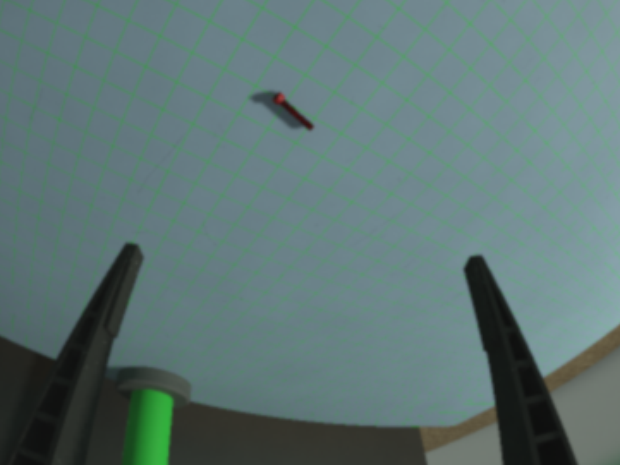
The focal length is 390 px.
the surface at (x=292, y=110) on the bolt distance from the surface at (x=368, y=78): 41 millimetres
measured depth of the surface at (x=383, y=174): 223 millimetres
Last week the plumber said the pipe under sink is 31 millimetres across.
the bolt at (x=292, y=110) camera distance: 184 millimetres
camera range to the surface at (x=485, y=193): 244 millimetres
